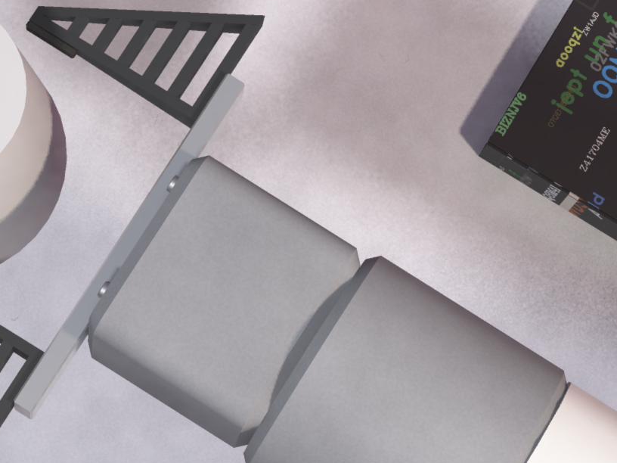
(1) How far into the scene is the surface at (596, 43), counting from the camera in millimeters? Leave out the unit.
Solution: 1236
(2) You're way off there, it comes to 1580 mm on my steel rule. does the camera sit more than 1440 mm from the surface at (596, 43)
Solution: yes
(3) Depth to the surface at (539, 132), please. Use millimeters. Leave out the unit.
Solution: 1567
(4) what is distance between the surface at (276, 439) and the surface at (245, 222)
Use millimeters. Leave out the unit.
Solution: 74
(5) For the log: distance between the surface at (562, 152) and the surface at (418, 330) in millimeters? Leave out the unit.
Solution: 460
